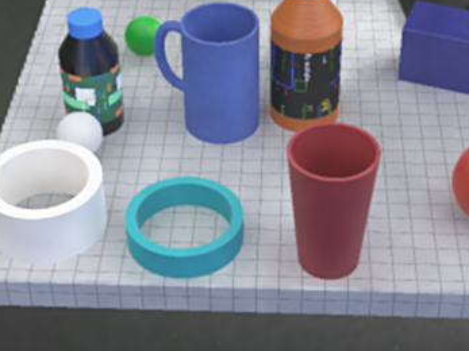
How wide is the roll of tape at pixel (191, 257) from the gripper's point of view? 9.1 centimeters
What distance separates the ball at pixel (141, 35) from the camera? 109.2 centimeters
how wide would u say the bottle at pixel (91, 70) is 5 centimeters
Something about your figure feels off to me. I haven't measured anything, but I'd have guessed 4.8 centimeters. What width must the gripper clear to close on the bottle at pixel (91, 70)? 5 centimeters
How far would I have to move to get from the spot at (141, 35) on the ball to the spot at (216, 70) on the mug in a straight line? 15.7 centimeters
